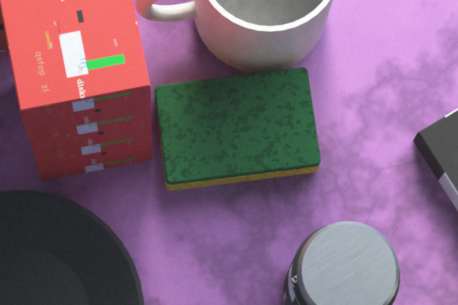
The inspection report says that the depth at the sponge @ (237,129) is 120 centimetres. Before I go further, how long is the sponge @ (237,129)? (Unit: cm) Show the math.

Depth: about 120.0 cm (given)
Endpoints: (160, 138), (314, 119)
Size in the image = sqrt((314 - 160)^2 + (138 - 119)^2) = 155 px
Focal length: about 2040 px
Physical size = depth * size in the image / focal length = 120.0 * 155 / 2040 = 9.1 cm
